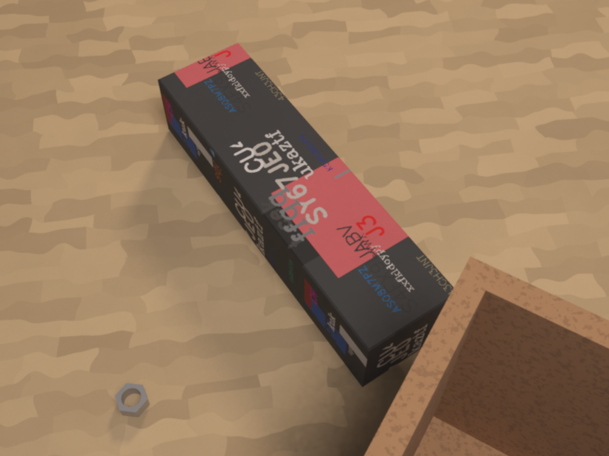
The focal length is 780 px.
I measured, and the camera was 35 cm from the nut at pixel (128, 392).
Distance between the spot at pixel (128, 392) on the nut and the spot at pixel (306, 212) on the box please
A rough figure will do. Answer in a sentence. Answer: It comes to 11 cm.
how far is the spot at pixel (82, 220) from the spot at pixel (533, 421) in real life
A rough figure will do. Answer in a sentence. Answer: I get 24 cm.
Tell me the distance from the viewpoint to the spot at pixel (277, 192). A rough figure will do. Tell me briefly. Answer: Depth: 36 cm.
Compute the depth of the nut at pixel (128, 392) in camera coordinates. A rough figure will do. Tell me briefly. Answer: 35 cm, as you mentioned.
